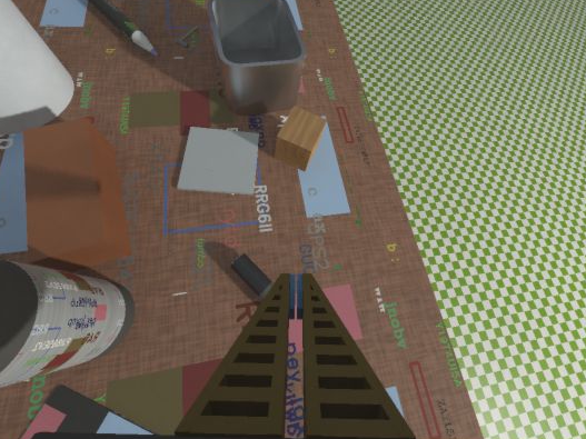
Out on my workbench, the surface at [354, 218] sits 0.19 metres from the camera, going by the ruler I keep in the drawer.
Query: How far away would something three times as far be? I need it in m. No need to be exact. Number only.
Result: 0.57
